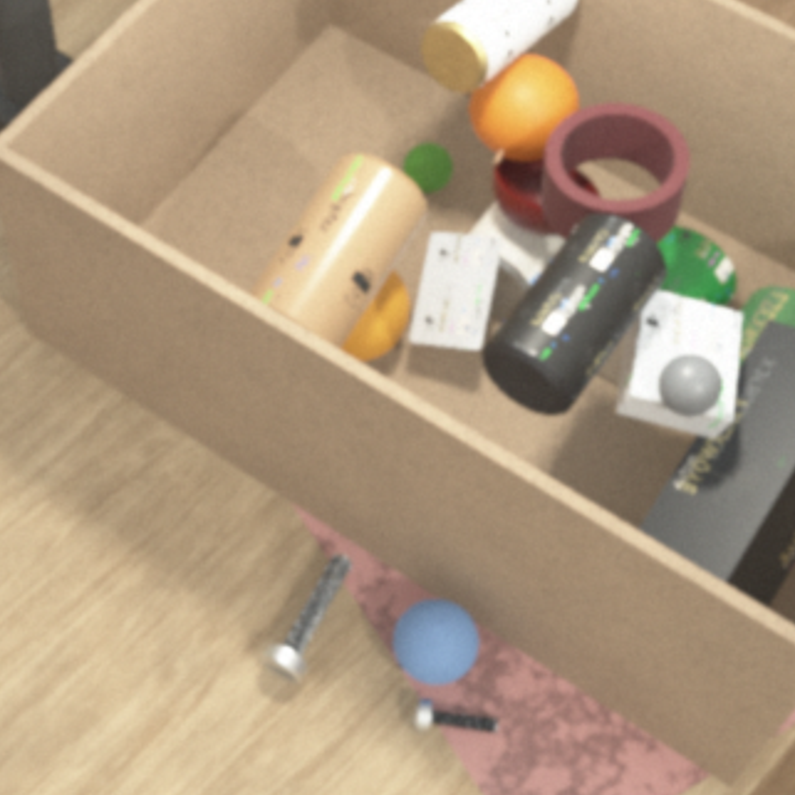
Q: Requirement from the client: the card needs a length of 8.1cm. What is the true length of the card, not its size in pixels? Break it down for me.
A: Distance ≈ 118.8 cm
Edge pixels: (444, 345), (466, 236)
Span in pixels = √((466 - 444)² + (345 - 236)²) = 111 px
Focal length ≈ 1630 px
Real span = distance × span in pixels / focal length = 118.8 × 111 / 1630 = 8.1 cm
